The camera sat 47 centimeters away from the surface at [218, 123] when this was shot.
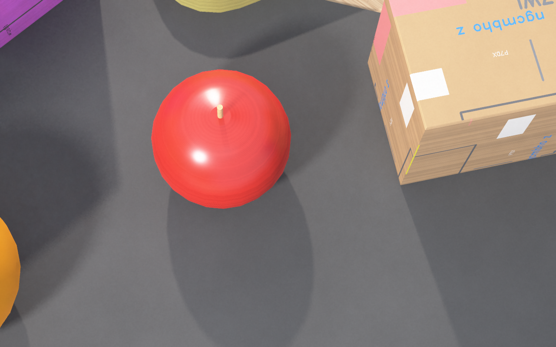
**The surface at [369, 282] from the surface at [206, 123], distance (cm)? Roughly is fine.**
11

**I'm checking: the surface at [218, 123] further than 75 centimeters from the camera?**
No

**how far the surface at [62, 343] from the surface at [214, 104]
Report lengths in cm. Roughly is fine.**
13

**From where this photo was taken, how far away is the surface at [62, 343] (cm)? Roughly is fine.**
50

